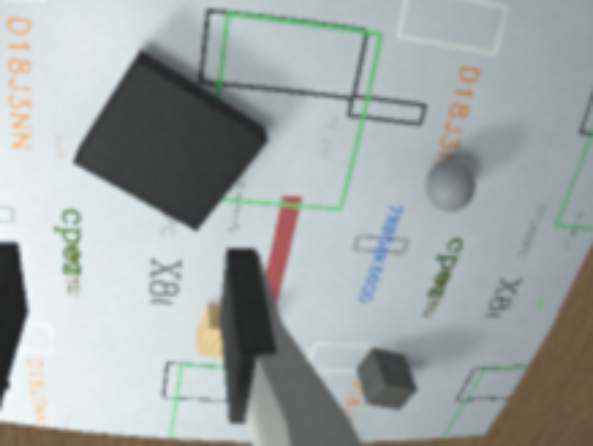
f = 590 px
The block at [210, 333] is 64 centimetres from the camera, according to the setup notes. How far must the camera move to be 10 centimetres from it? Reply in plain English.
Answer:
That comes to 54 centimetres.
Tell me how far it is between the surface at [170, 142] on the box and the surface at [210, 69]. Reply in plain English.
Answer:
The direct distance between the surface at [170, 142] on the box and the surface at [210, 69] works out to 7.9 centimetres.
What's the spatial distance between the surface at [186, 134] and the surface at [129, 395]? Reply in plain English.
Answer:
In the real scene, the surface at [186, 134] and the surface at [129, 395] are separated by 40.9 centimetres, point to point.
